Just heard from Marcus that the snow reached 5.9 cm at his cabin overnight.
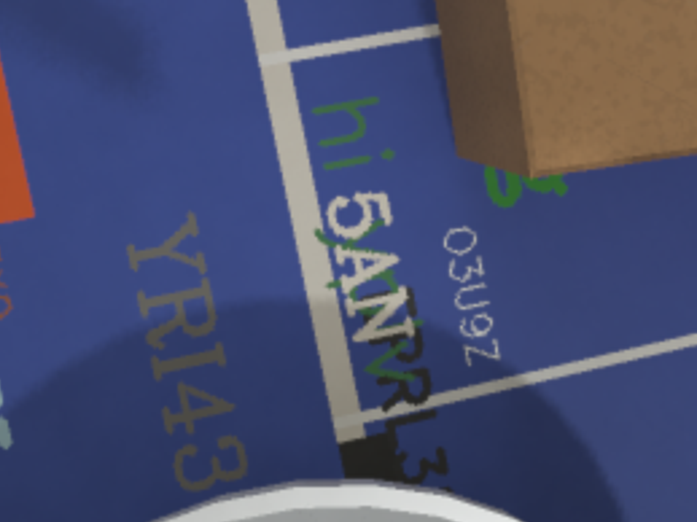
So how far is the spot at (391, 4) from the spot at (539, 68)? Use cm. 8.9 cm
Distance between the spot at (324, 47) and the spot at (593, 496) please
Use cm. 9.3 cm
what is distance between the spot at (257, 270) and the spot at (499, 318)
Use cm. 4.2 cm
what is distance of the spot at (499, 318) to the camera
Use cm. 22.9 cm
